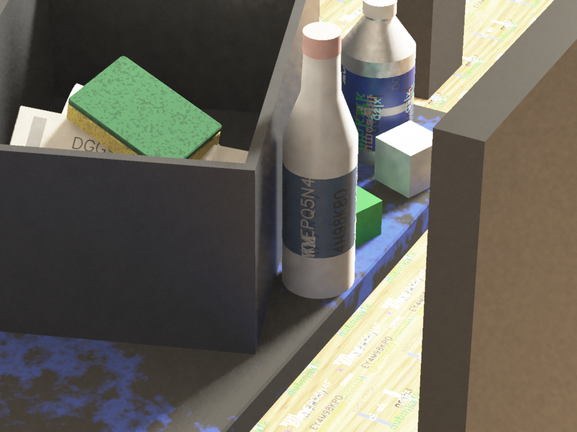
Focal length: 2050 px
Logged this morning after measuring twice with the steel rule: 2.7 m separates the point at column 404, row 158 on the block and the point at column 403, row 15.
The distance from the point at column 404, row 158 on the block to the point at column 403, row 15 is 2.7 m.
